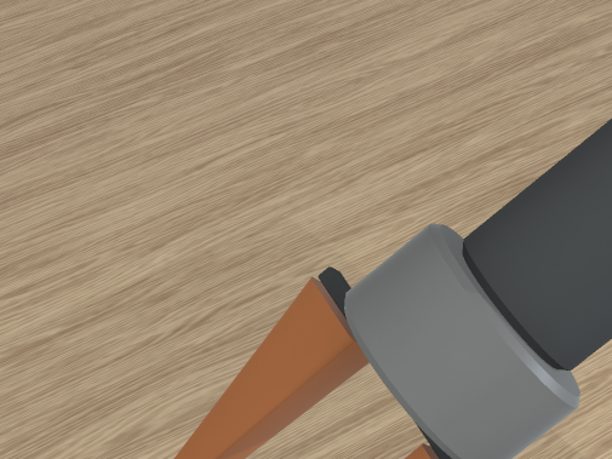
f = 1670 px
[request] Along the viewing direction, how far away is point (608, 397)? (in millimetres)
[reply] 2287 millimeters
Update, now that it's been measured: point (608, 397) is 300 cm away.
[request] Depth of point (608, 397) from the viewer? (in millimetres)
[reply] 3000 millimeters
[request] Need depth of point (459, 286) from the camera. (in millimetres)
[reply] 670 millimeters
